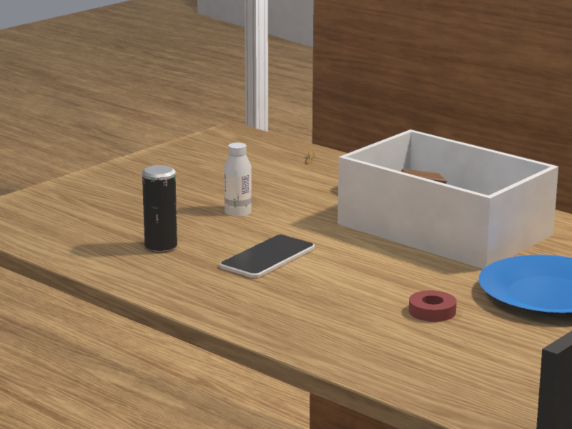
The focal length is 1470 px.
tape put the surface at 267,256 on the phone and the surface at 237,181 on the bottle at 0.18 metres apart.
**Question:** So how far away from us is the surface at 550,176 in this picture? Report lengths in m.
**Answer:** Approximately 2.03 metres

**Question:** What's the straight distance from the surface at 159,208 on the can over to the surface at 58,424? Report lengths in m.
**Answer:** Approximately 1.19 metres

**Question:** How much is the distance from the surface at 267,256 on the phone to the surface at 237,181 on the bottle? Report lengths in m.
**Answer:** 0.18 metres

